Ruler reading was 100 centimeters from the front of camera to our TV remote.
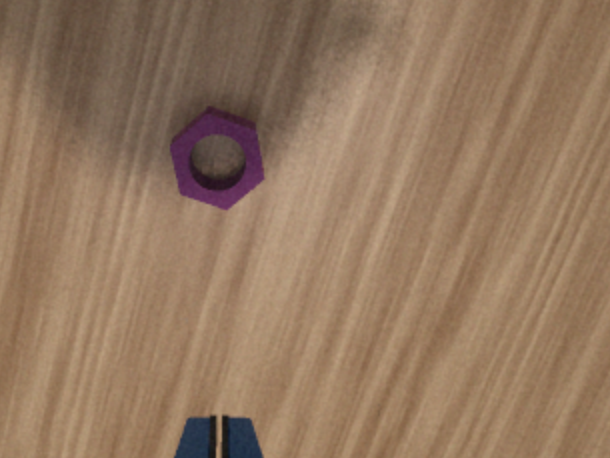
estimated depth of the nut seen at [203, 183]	25.3 centimeters
